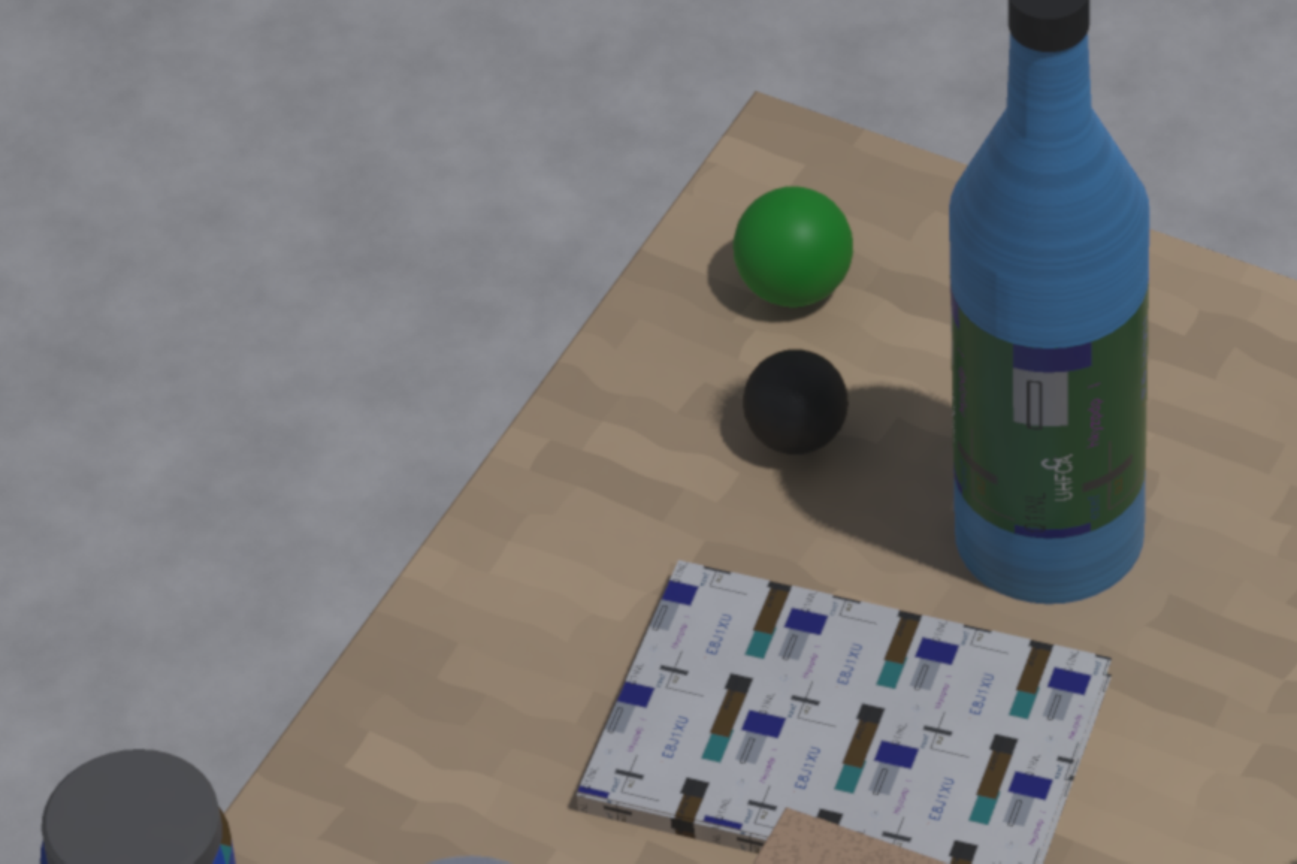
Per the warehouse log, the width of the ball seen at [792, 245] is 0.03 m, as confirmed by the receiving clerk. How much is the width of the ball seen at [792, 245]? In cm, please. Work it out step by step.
True size: about 3.0 cm (as stated)
Answer: 3.0 cm
